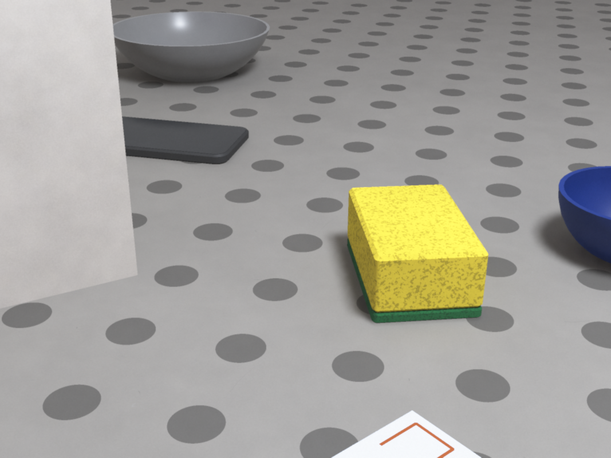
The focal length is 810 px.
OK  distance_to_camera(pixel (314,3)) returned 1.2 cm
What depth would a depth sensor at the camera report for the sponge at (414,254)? Roughly 0.4 meters.
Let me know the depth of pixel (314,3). 1.2 cm can't be right. It looks like about 1.2 meters.
